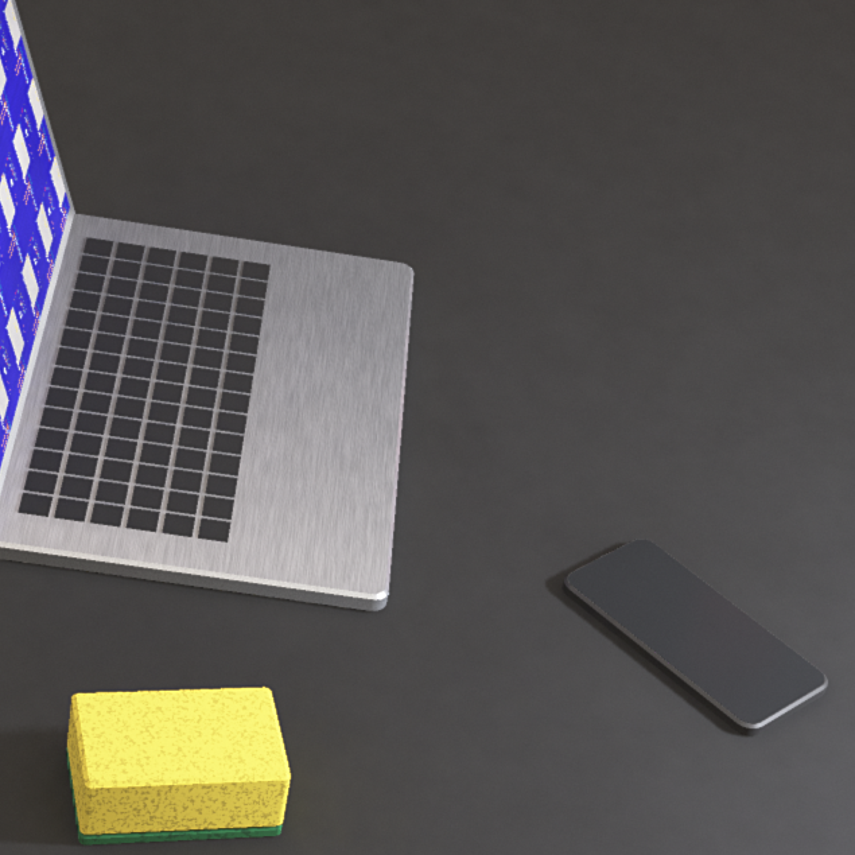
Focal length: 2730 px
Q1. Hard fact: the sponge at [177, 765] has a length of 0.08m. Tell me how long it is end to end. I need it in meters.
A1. 0.08m

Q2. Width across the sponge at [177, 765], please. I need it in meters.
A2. 0.06m

